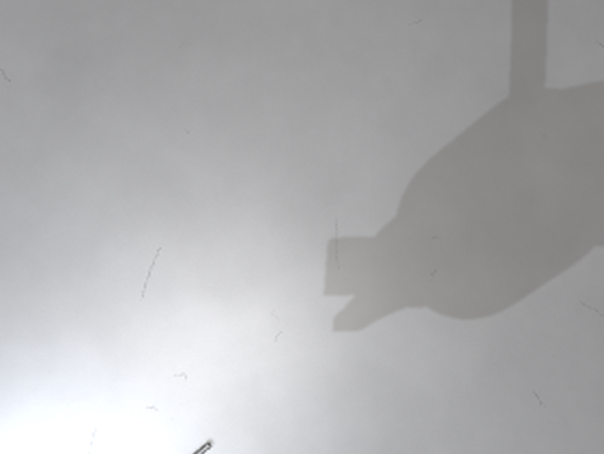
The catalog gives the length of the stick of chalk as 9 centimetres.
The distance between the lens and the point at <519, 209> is 30 centimetres.
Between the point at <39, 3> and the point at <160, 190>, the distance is 11 centimetres.
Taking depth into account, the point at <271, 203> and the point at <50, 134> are 11 centimetres apart.
